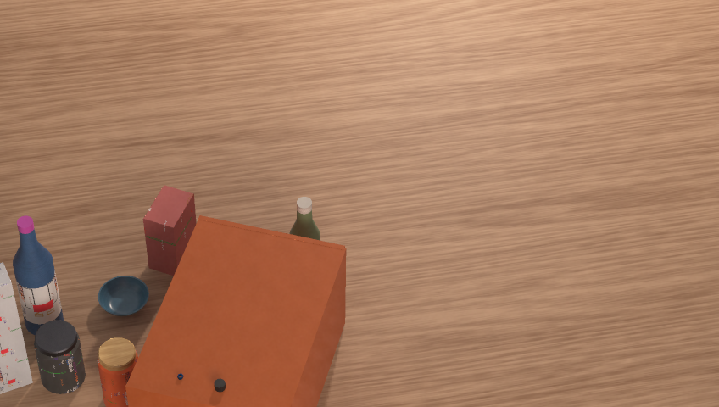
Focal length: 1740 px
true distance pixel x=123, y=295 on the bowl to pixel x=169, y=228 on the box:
0.18 metres.
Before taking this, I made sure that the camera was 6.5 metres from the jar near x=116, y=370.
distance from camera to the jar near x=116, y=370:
6.5 metres.
